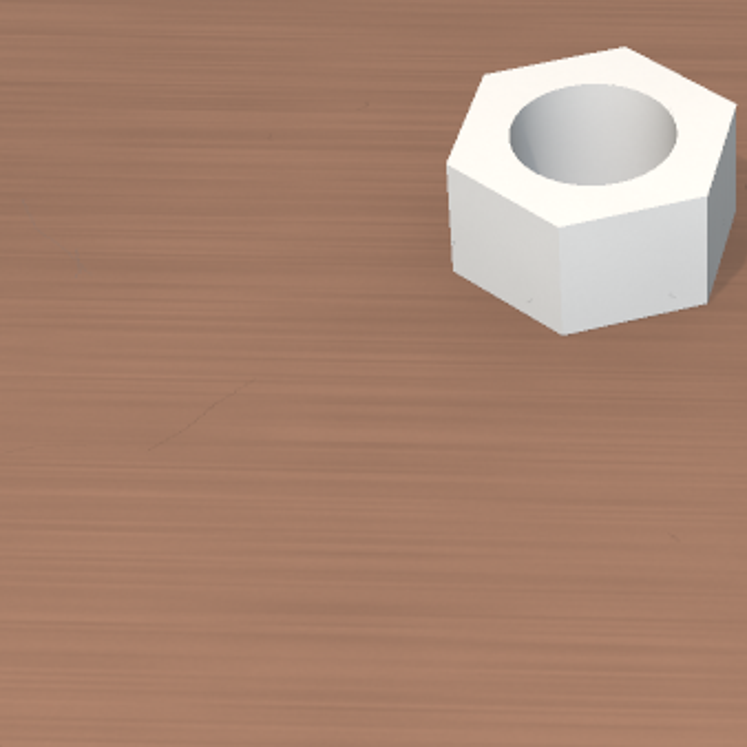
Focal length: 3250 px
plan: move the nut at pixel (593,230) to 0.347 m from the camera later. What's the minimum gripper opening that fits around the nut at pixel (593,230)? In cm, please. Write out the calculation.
Distance ~ 47.5 cm
Opposite edges: (449, 191), (734, 191)
Size in the image = 734 - 449 = 285 px
True size = distance * size in the image / focal length = 47.5 * 285 / 3250 = 4.2 cm
